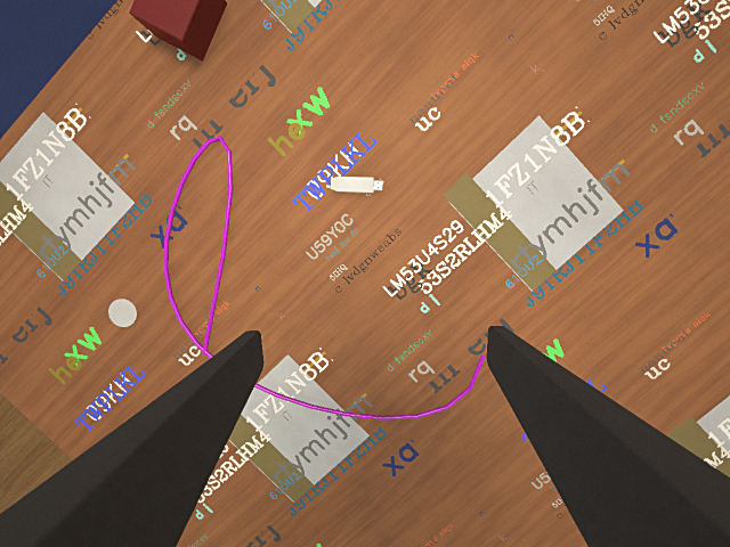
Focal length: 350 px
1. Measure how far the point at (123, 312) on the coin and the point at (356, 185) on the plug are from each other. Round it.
About 9 in.
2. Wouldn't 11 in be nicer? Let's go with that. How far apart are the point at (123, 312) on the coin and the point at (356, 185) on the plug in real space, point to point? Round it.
About 9 in.
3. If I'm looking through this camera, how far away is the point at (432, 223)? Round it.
About 11 in.
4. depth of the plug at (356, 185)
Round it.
About 11 in.
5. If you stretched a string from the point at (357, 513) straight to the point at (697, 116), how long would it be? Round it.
About 16 in.
